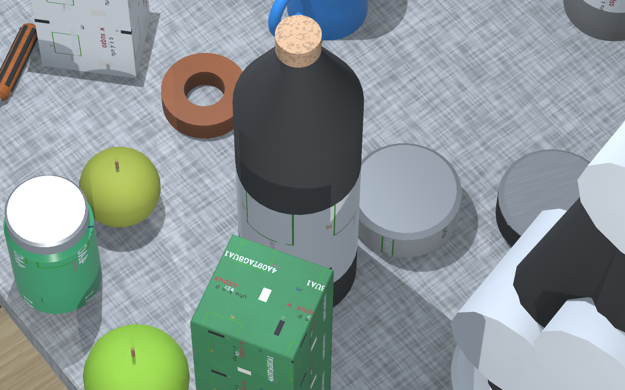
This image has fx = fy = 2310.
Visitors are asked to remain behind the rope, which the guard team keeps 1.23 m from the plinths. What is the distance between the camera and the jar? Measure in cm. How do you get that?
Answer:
Actual span ≈ 6.3 cm
Edge pixels: (8, 251), (96, 237)
Span in the image = √((96 − 8)² + (251 − 237)²) = 89 px
Distance from the camera = focal length × actual span ÷ span in the image = 2310 × 6.3 ÷ 89 = 163.5 cm
